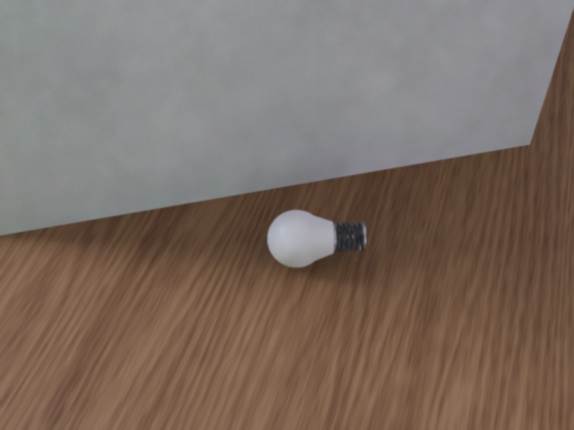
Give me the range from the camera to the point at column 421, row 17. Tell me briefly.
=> The depth is 29.2 cm.
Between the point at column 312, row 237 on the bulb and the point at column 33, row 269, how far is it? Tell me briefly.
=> Straight line: 10.5 cm.
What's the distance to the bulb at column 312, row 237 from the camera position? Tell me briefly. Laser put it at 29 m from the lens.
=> It looks closer to 29.3 cm, so I'd double-check that 29 m.
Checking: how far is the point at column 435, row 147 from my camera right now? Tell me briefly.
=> I'd estimate 34.4 cm.
